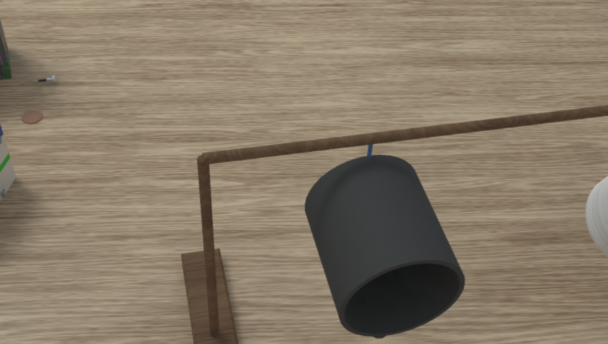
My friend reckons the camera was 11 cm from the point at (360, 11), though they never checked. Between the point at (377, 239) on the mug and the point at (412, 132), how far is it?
Going straight from the point at (377, 239) on the mug to the point at (412, 132) covers 7 cm.
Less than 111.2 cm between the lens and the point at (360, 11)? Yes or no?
Yes.
